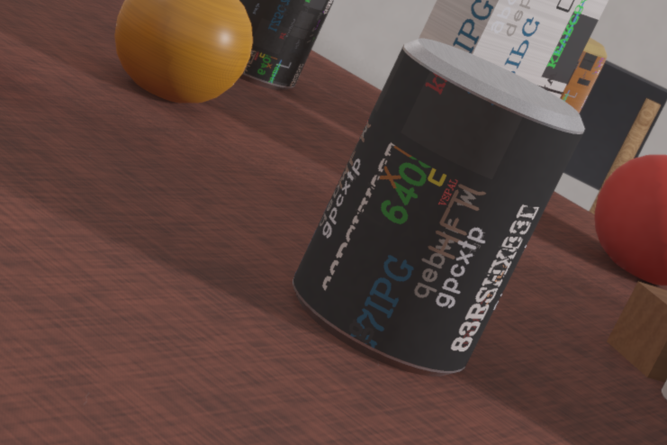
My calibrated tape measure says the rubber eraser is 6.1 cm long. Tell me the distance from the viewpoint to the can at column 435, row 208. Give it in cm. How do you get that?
Actual size ≈ 11.9 cm
Endpoints: (361, 351), (503, 69)
Size in pixels = √((503 - 361)² + (351 - 69)²) = 316 px
Focal length ≈ 1500 px
Distance from the camera = focal length × actual size / size in pixels = 1500 × 11.9 / 316 = 56.5 cm
